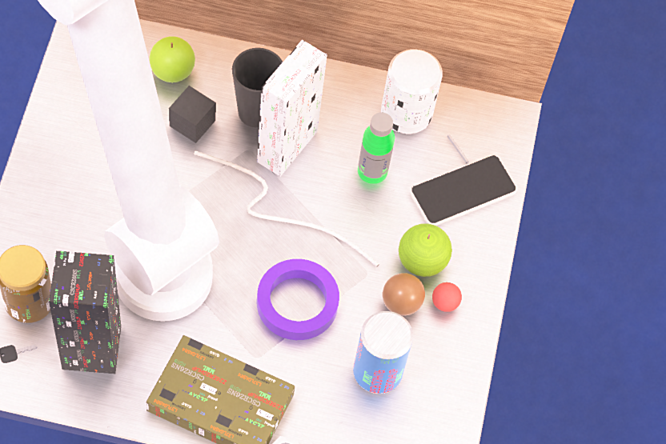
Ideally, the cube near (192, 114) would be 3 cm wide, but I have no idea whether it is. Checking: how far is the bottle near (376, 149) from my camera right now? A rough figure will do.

219 cm

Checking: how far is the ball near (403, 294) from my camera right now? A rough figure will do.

214 cm

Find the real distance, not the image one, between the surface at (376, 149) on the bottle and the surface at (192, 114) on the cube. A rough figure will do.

27 cm

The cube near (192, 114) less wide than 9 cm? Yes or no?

yes

